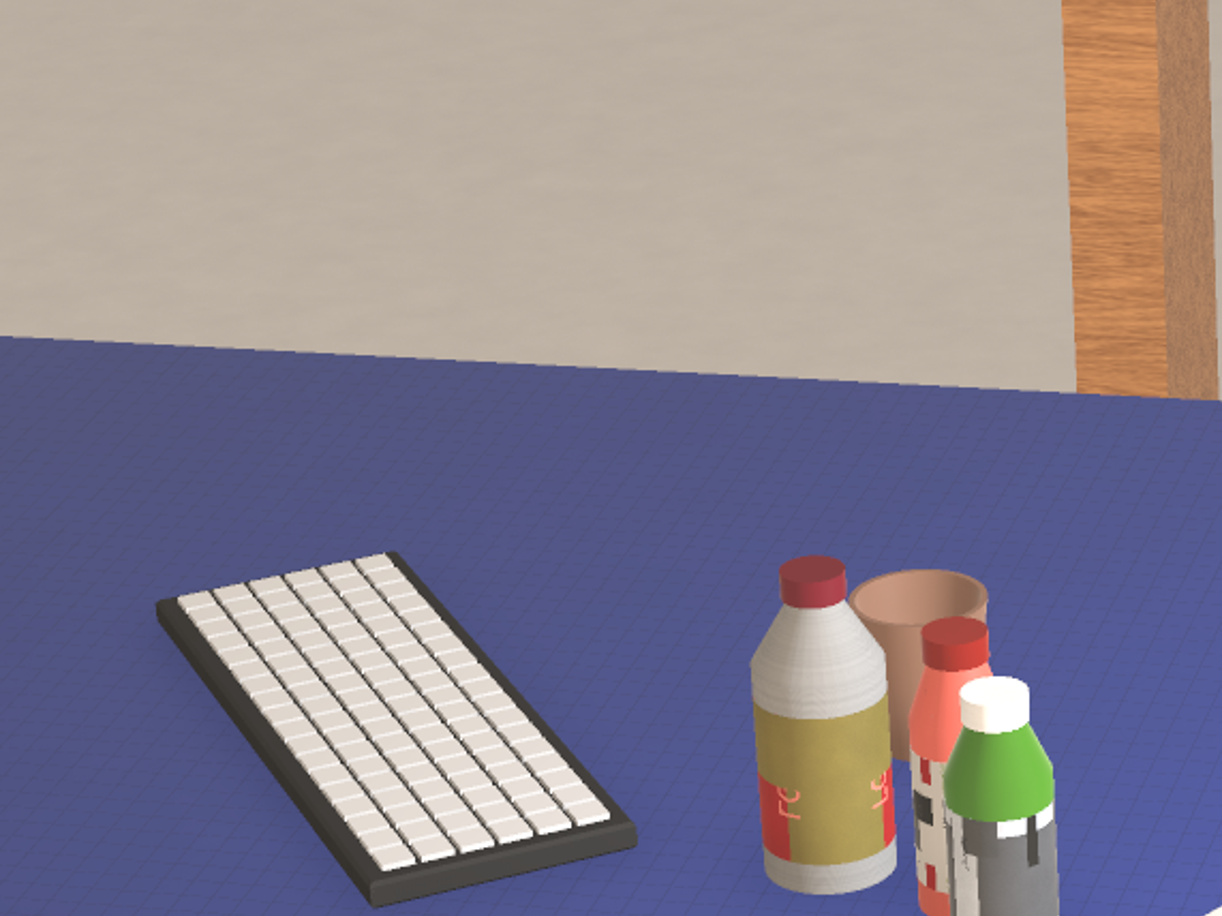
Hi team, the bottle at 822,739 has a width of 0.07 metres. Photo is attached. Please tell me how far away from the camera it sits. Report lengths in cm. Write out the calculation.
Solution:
Real size ≈ 7.0 cm (given)
Edges: (756, 729), (887, 721)
Size in pixels = √((887 - 756)² + (729 - 721)²) = 131 px
Focal length ≈ 5330 px
Distance = focal length × real size / size in pixels = 5330 × 7.0 / 131 = 284.8 cm
